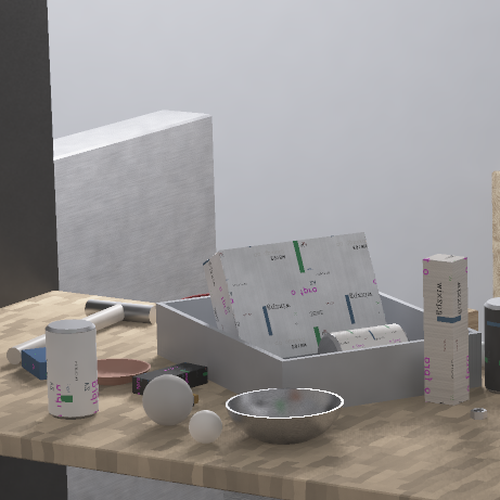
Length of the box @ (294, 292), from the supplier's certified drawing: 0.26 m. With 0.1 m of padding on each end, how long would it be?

Going by the figure you gave, it's 0.46 m.

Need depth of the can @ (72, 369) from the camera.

5.04 m from the camera.

